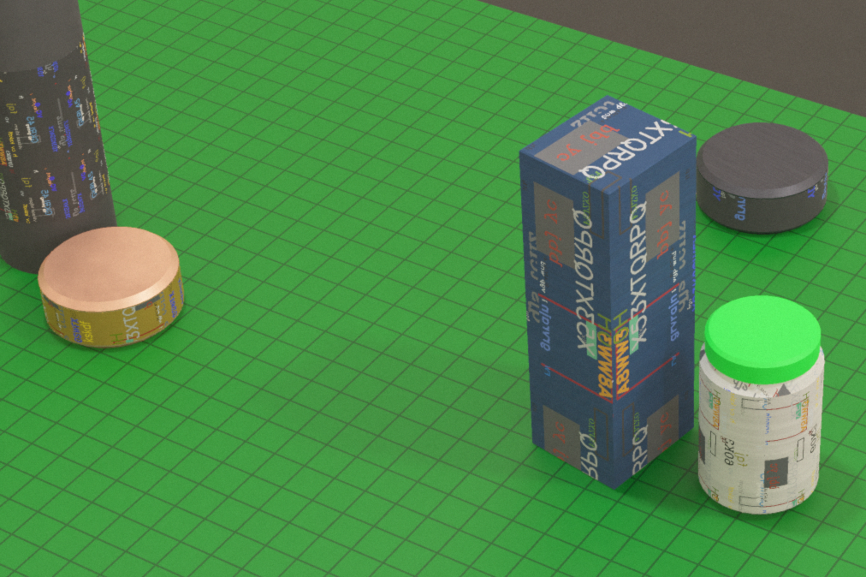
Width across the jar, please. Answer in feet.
about 0.2 feet
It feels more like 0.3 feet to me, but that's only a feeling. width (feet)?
about 0.2 feet
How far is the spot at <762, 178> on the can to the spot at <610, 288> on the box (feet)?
about 1 foot
